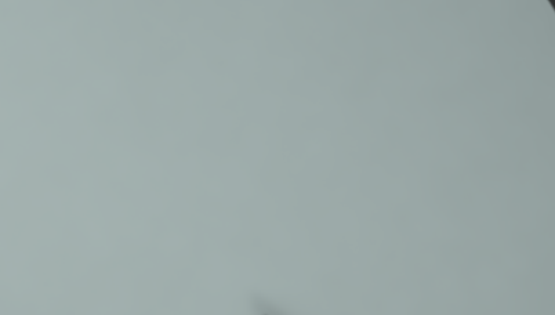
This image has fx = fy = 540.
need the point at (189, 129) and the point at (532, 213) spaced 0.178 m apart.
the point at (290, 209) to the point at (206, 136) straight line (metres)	0.055
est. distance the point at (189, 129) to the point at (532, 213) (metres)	0.187
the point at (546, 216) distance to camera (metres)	0.271
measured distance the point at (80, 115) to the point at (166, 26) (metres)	0.065
